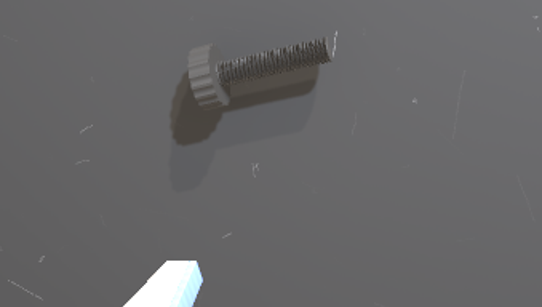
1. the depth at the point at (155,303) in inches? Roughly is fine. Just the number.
5
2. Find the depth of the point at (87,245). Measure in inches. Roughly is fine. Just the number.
8
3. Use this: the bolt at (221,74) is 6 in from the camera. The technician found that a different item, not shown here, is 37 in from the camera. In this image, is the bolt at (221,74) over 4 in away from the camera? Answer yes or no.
Yes
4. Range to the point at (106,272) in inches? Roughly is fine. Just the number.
8
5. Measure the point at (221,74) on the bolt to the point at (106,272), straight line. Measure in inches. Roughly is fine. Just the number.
3
